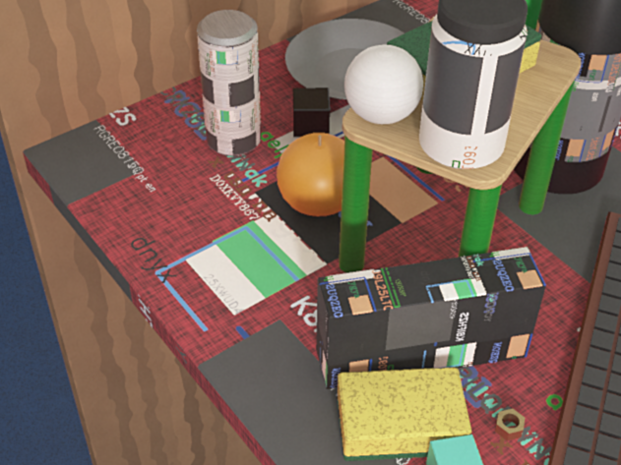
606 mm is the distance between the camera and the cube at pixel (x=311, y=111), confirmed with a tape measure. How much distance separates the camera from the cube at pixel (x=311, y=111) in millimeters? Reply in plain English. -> 606 millimeters.
